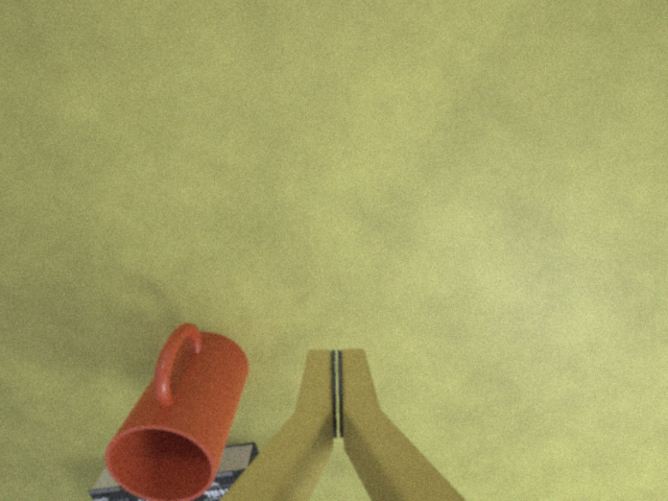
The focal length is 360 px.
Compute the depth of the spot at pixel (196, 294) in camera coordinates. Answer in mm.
309 millimeters

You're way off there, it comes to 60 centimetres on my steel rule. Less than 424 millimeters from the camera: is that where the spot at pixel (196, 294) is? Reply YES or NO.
NO

